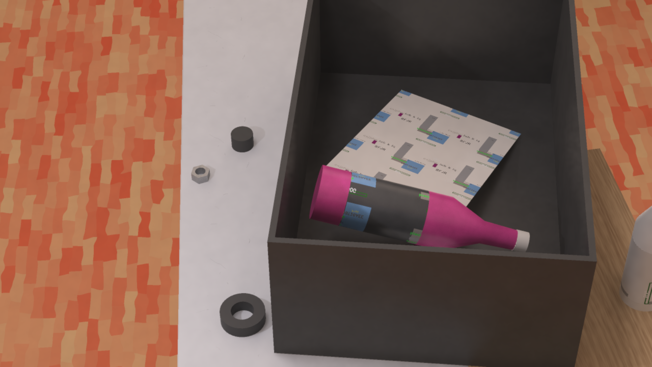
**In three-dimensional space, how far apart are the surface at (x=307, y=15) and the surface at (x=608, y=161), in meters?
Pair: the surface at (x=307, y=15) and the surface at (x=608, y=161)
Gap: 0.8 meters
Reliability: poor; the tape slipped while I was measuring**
1.42 meters

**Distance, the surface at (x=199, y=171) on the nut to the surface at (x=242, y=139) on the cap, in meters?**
0.08 meters

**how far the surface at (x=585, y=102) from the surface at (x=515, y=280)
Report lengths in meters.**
1.77 meters

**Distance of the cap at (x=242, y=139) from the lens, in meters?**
1.96 meters

